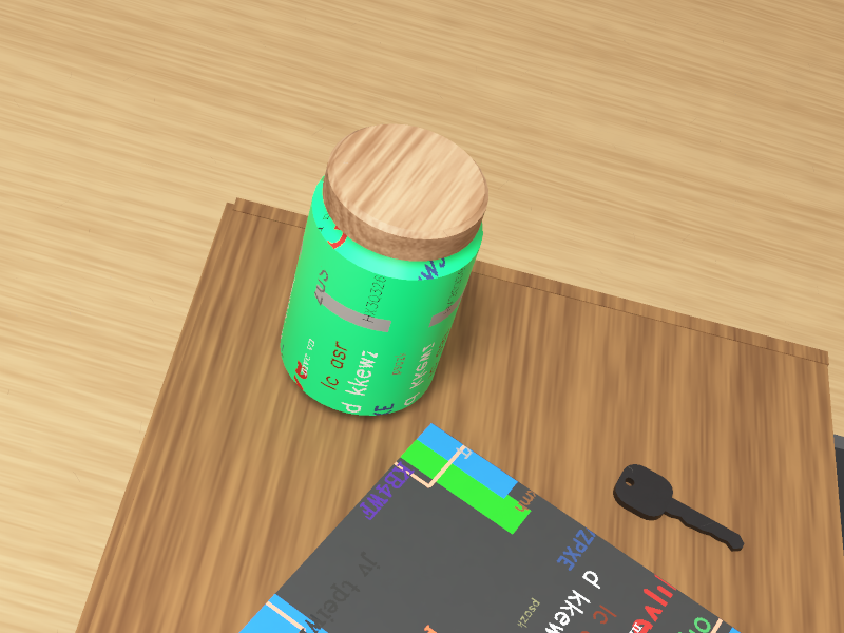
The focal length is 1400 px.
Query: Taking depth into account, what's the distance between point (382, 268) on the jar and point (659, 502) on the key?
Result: ~0.156 metres
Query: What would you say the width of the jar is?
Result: ~0.062 metres
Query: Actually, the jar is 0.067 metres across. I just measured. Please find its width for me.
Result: 0.067 metres
